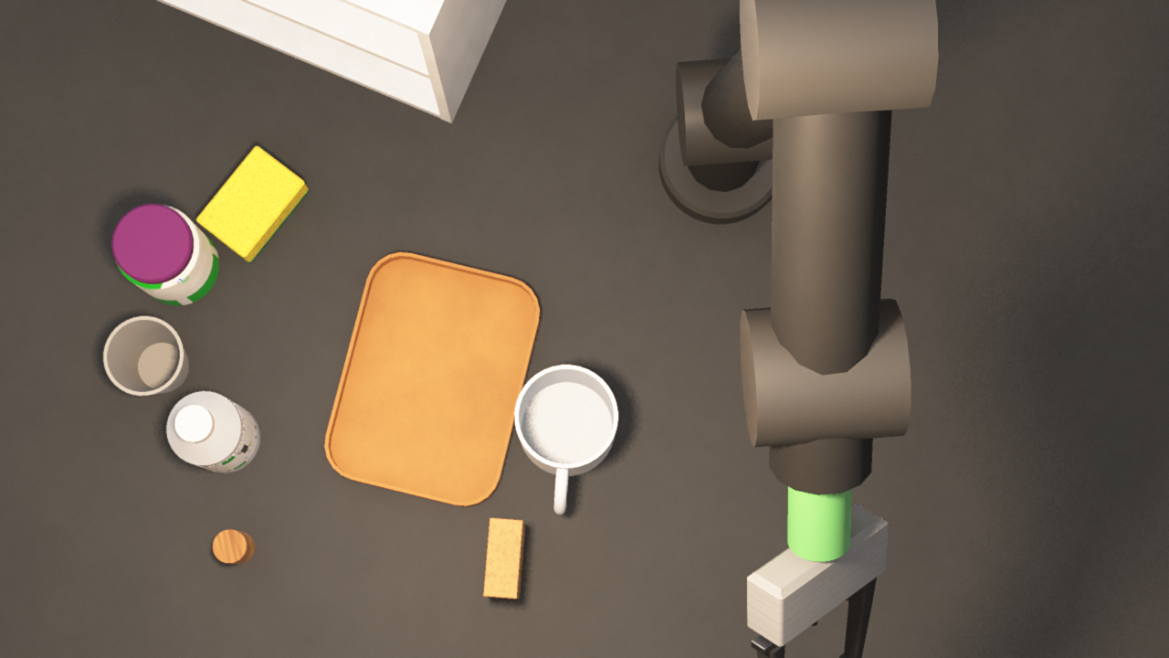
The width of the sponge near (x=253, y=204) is 0.09 m.
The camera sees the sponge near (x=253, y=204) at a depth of 1.69 m.
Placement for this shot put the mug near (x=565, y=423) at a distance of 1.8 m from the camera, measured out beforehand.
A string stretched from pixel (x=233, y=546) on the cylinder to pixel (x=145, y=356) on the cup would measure 0.21 m.
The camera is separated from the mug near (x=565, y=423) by 1.8 m.
